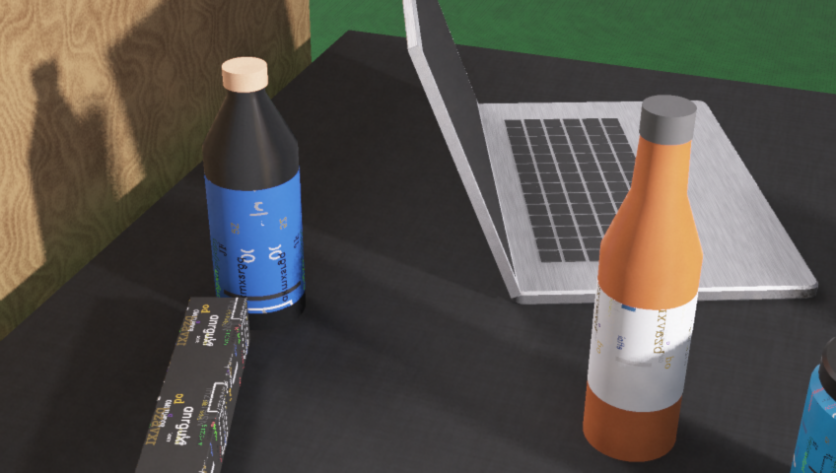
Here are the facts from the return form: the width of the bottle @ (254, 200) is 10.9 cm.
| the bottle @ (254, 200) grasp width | 10.9 cm |
